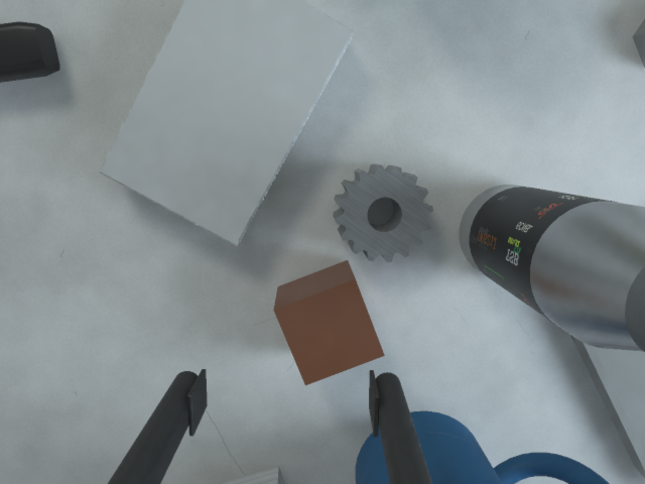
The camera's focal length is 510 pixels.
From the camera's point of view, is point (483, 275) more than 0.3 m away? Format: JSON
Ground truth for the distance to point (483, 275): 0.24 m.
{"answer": false}
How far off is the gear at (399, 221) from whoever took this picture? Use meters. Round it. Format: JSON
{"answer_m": 0.21}
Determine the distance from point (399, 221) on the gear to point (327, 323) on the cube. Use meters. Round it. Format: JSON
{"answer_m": 0.05}
